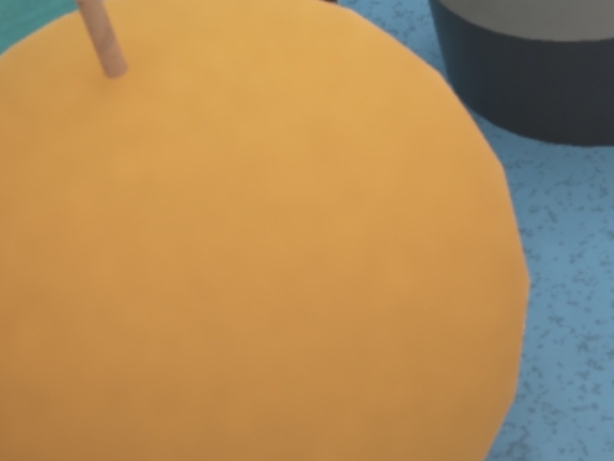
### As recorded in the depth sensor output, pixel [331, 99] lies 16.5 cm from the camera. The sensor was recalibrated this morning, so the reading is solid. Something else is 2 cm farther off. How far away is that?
18.5 cm

